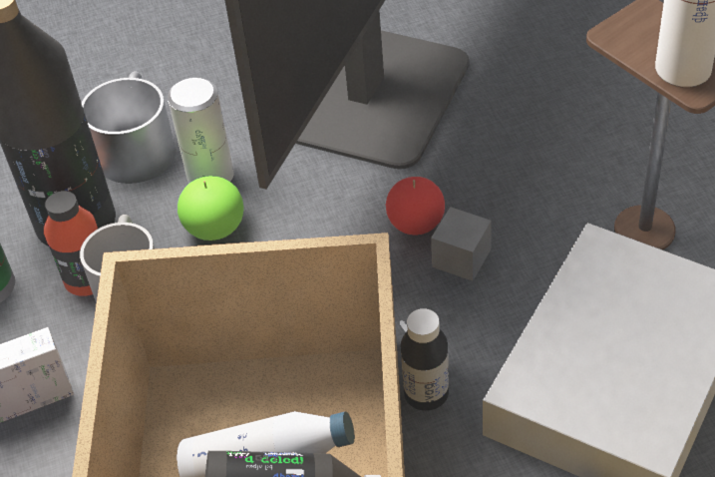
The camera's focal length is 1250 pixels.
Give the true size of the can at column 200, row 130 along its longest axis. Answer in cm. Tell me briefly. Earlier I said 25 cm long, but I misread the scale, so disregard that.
Somewhere around 11.4 cm.
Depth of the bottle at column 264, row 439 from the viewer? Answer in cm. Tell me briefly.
Estimated at 111.6 cm.
